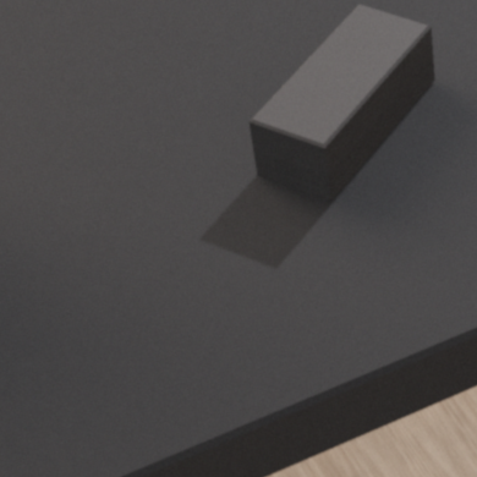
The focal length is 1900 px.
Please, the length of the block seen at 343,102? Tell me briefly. 8.5 cm or so.
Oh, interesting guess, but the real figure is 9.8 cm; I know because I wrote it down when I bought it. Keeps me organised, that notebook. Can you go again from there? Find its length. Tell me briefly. 9.8 cm.
